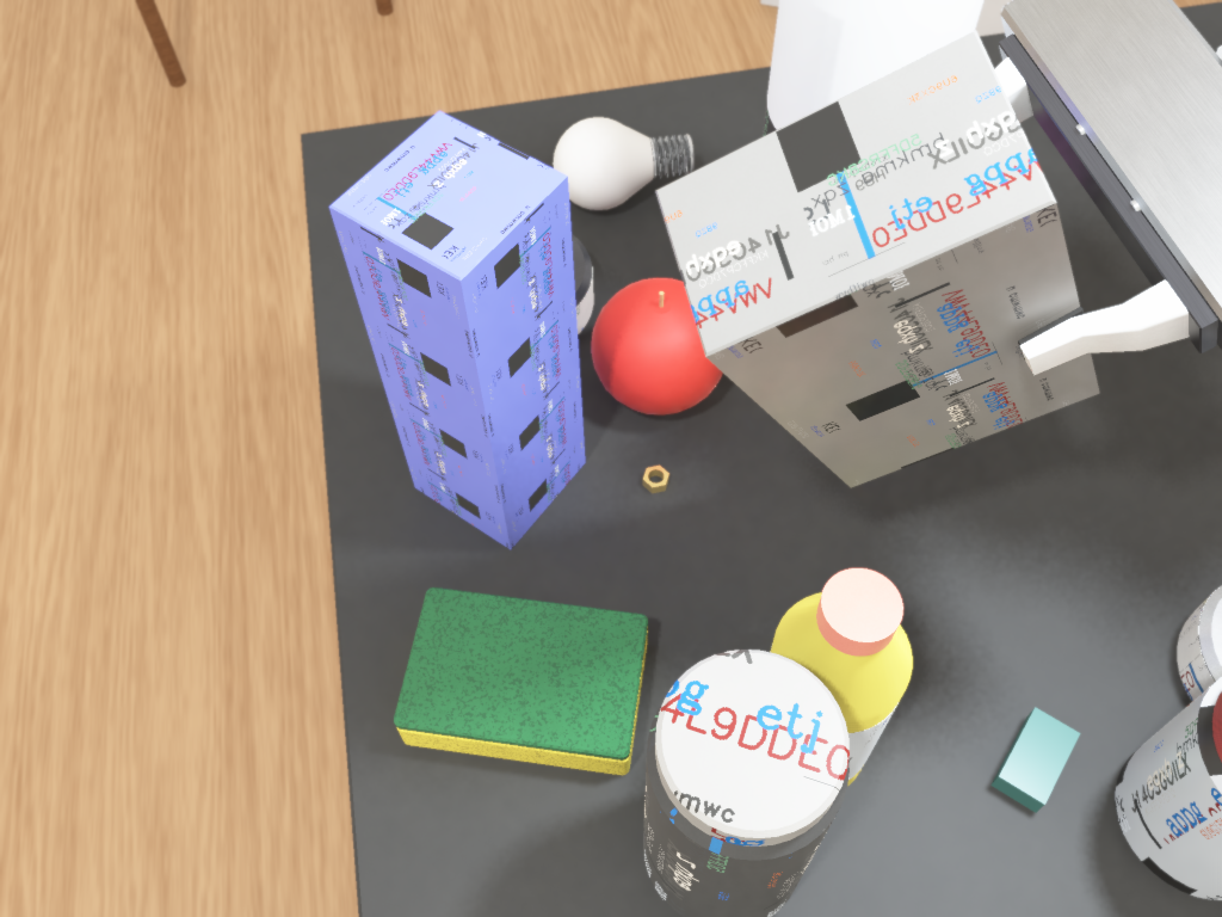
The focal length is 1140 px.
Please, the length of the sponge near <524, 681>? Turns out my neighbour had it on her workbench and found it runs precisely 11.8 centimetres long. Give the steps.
Actual size = 11.8 cm (given)
There's nothing to calculate: the length is 11.8 cm.
